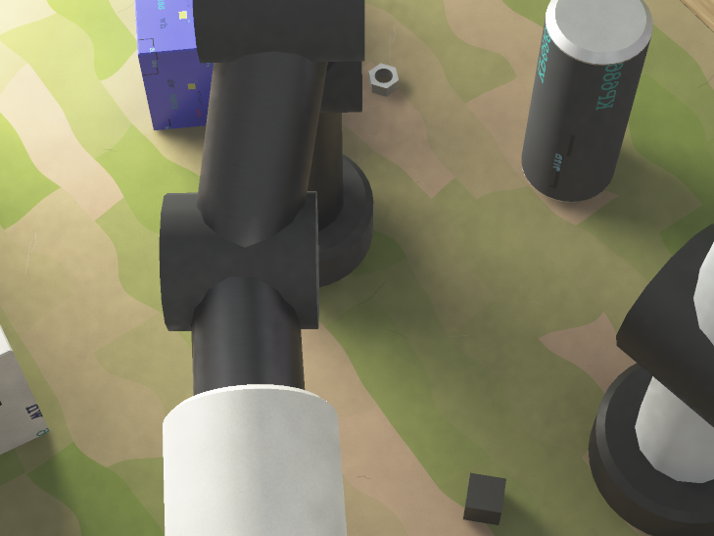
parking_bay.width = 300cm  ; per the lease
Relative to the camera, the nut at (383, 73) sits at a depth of 87.7cm.
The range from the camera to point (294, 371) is 59.2cm.
